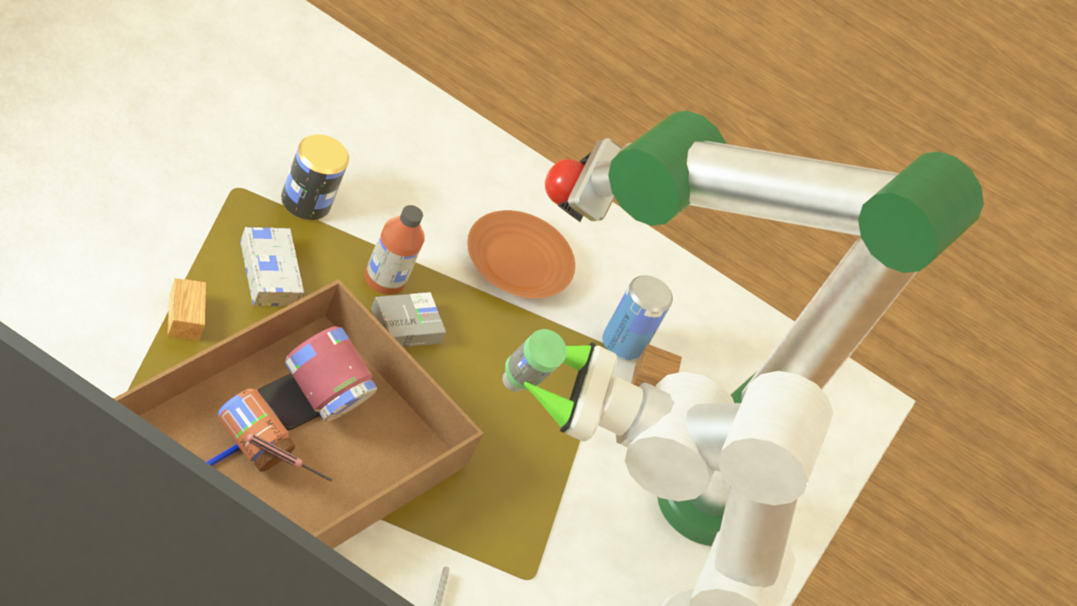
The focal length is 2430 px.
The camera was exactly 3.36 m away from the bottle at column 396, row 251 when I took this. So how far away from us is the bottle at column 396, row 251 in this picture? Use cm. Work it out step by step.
Distance from the camera = 336.0 cm (from the question)
No estimate is needed, so the answer is 336.0 cm.
